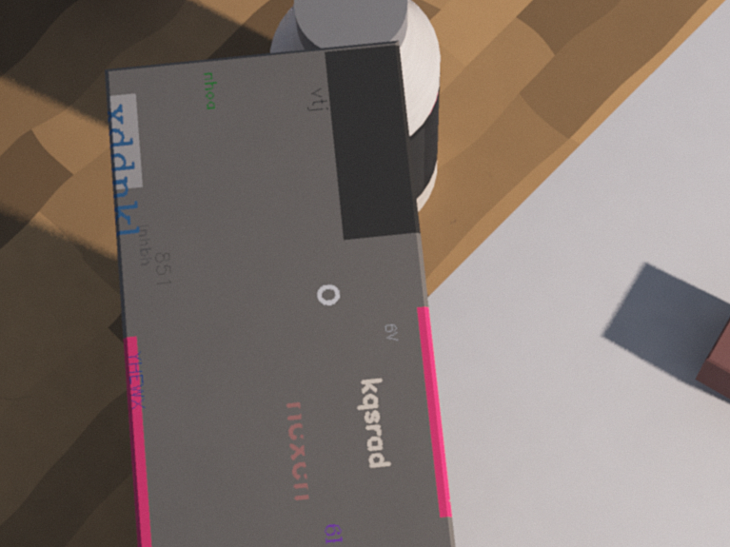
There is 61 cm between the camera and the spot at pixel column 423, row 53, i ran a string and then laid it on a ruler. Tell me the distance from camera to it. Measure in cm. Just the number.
61
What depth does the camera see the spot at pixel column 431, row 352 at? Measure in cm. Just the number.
40.2
